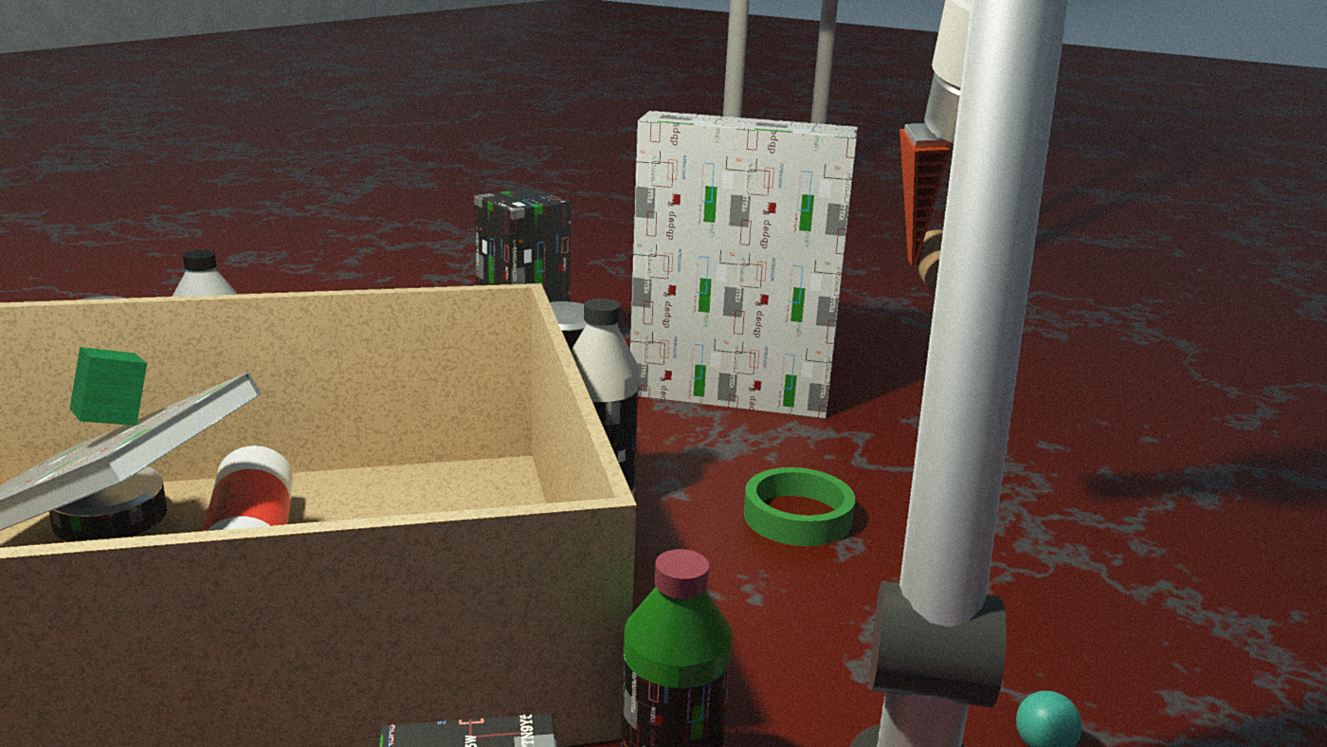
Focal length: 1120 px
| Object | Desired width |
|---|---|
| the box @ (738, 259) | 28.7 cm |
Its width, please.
20.8 cm
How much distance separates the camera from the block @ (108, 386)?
80.3 cm
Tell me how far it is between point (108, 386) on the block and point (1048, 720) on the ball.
67.8 cm
